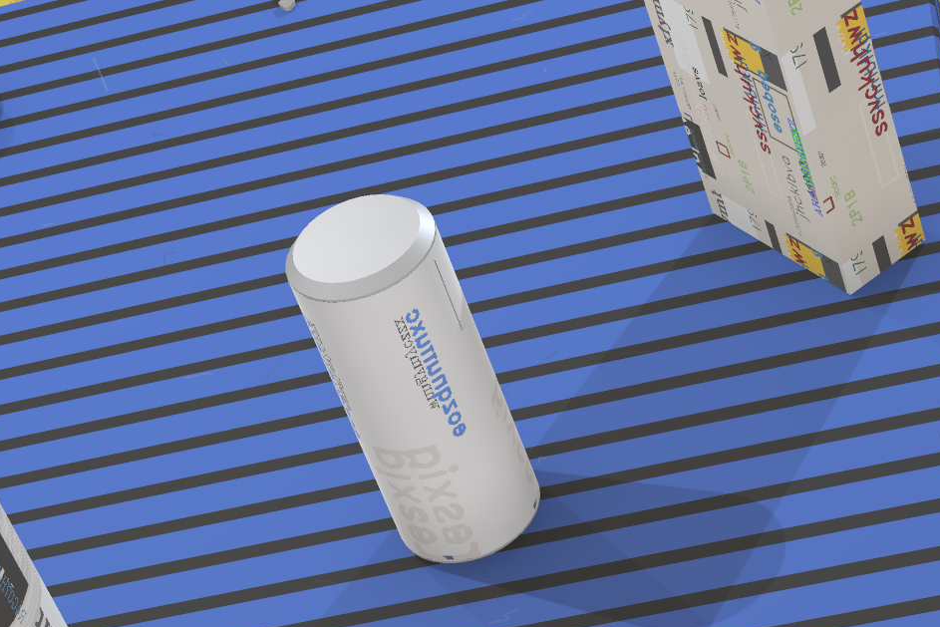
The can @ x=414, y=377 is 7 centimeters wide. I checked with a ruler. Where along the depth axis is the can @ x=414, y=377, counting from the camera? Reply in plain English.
The distance between the lens and the can @ x=414, y=377 is 141.9 centimeters.
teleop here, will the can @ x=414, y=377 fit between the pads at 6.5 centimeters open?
No
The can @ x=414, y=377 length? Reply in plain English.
The span of the can @ x=414, y=377 along its longest direction is 18.6 centimeters.
